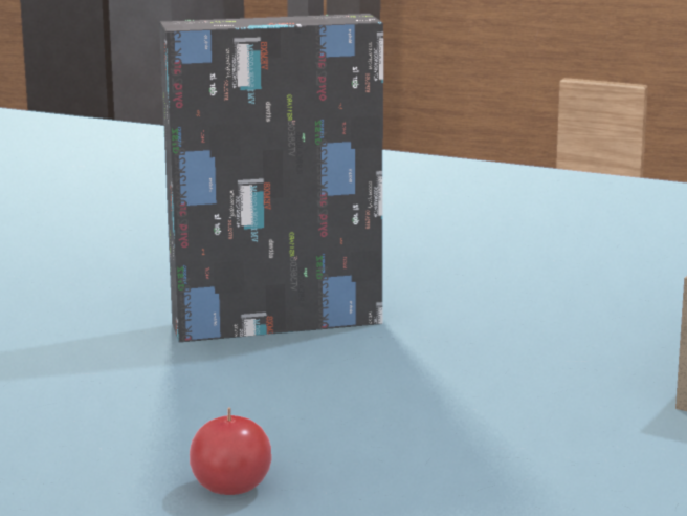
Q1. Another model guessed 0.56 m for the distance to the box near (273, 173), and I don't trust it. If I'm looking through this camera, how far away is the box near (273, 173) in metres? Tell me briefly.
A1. Depth: 1.46 m.

